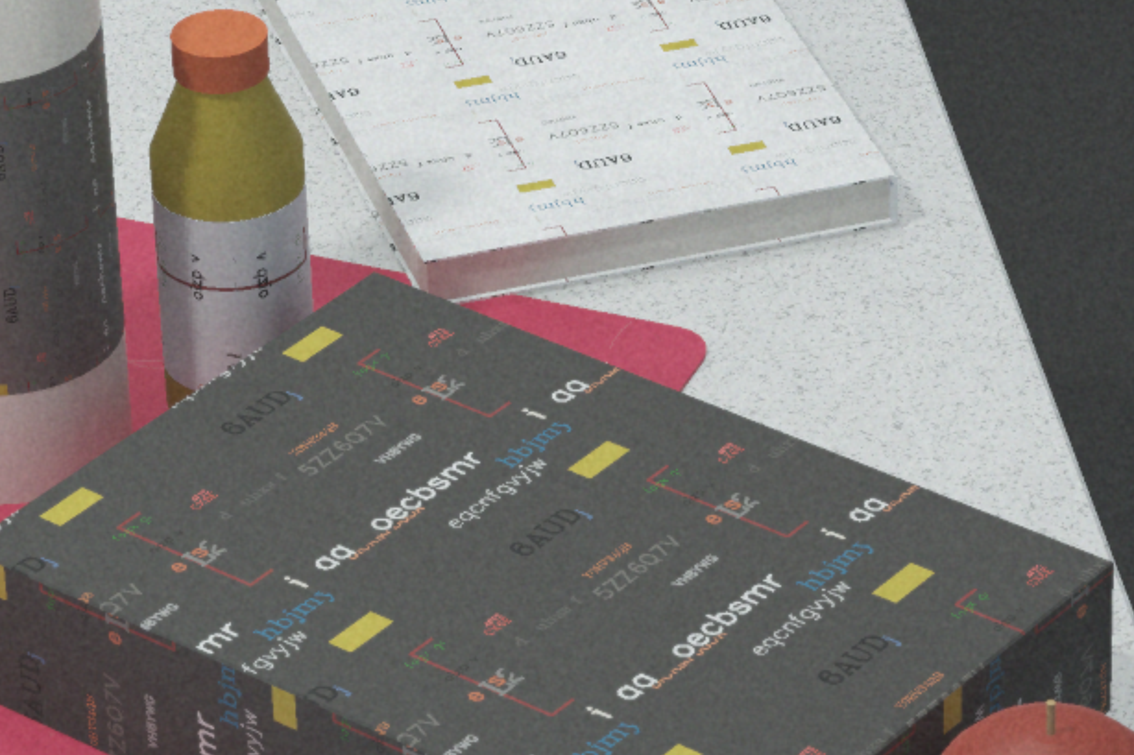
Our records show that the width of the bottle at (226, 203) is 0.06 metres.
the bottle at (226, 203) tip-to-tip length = 0.14 metres.
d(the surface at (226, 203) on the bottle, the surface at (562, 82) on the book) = 0.28 metres.
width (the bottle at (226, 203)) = 0.06 metres.
